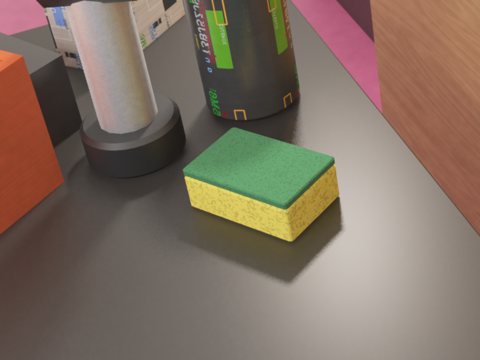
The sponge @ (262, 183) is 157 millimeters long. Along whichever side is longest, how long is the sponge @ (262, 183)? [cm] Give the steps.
Real size: about 15.7 cm (from the question)
No estimate is needed, so the answer is 15.7 cm.
